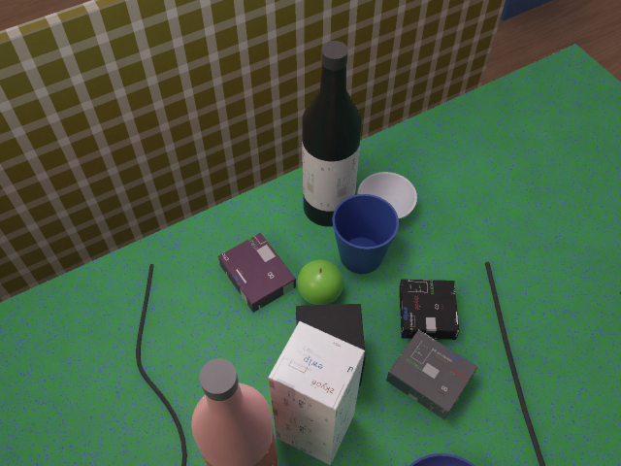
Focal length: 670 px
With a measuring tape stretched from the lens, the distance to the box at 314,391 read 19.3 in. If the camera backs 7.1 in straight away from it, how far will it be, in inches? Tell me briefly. That comes to 26.4 in.
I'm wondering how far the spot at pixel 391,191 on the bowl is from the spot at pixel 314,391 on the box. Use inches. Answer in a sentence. The straight-line distance between the spot at pixel 314,391 on the box and the spot at pixel 391,191 on the bowl is 13.3 in.
